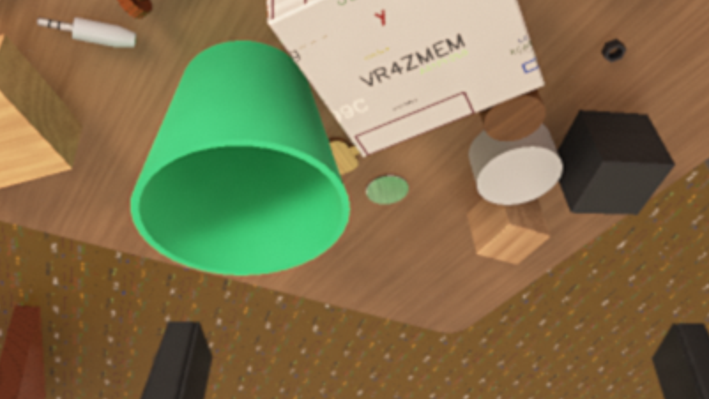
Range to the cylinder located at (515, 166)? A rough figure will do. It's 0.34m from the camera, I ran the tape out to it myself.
0.34m.
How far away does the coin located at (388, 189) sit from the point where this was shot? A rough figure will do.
Approx. 0.38m.
